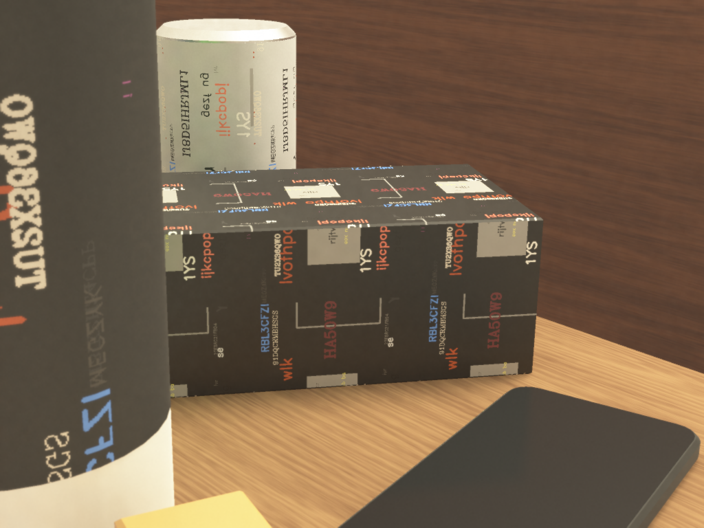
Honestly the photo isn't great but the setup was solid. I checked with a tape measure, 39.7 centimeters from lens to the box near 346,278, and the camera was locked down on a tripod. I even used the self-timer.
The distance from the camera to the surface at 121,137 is 25.2 centimeters.
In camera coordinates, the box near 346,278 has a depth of 39.7 centimeters.
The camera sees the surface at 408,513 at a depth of 30.9 centimeters.
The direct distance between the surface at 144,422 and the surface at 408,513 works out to 8.2 centimeters.
